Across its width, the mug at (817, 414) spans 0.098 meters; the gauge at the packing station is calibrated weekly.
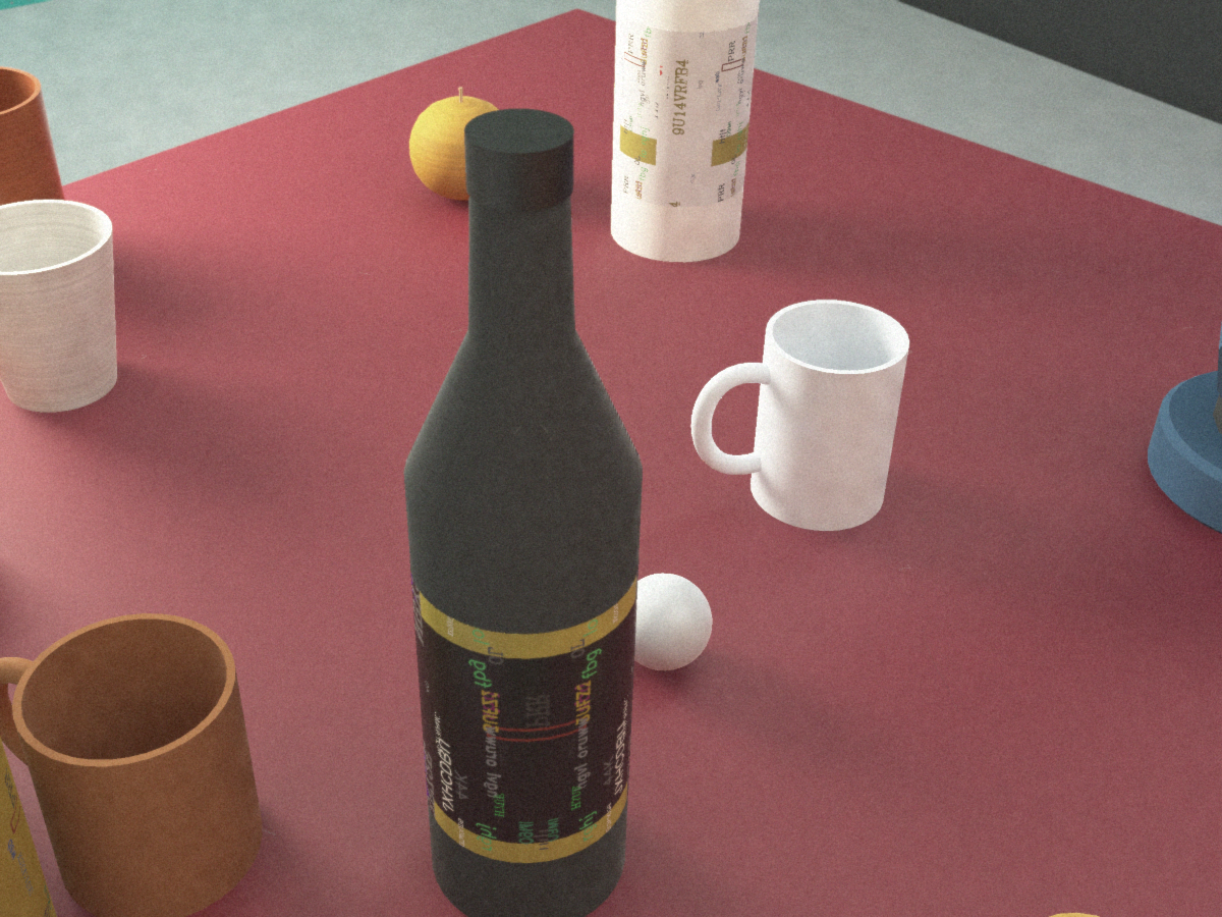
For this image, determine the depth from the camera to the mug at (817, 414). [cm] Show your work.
Real span ~ 9.8 cm (your figure)
Edges: (699, 394), (895, 426)
Apparent span = sqrt((895 - 699)**2 + (426 - 394)**2) = 199 px
Focal length ~ 1470 px
Distance = focal length * real span / apparent span = 1470 * 9.8 / 199 = 72.4 cm
